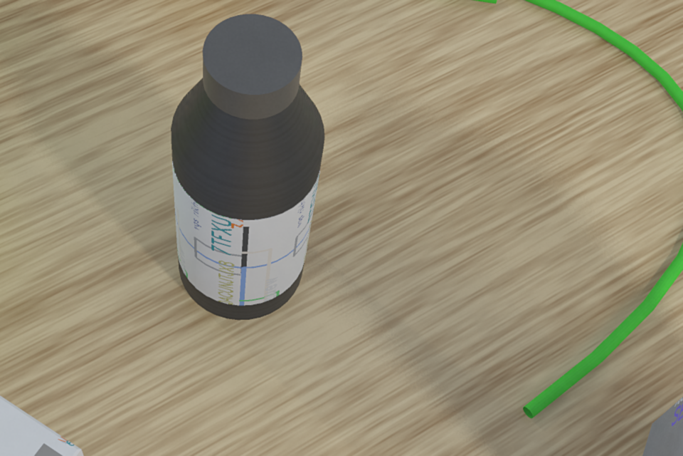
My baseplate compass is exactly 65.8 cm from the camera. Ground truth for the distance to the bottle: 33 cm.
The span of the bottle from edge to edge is 4.7 cm.
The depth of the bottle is 33 cm.
